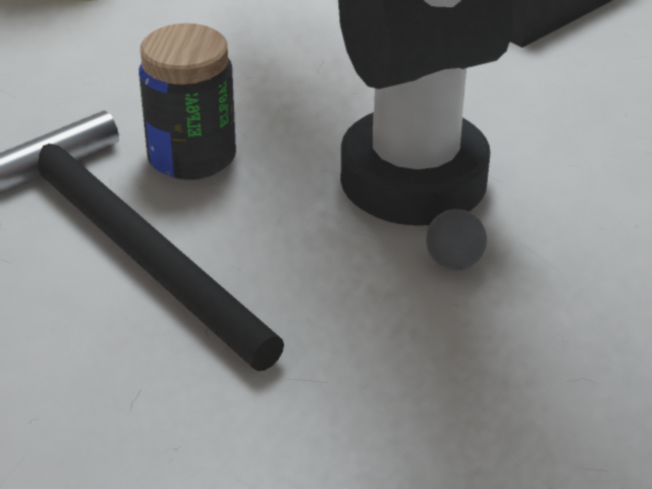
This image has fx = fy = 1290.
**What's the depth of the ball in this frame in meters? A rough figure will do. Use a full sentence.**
The camera is separated from the ball by 0.83m.

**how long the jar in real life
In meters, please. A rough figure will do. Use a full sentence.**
The span of the jar along its longest direction is 0.11m.

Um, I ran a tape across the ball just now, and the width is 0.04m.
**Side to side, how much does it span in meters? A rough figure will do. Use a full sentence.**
For the ball, the width is 0.04m.

